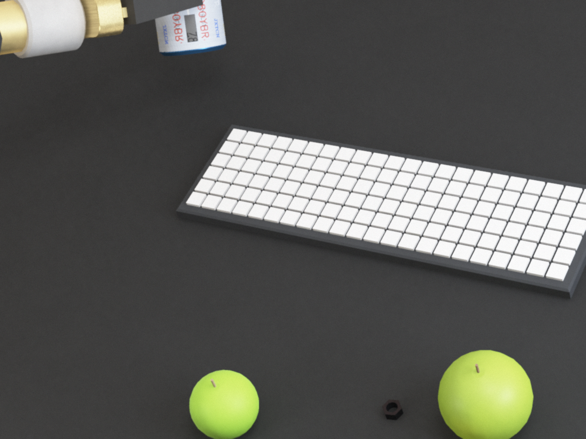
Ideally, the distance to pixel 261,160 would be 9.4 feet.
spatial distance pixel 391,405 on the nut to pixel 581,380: 0.6 feet.
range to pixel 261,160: 5.2 feet.
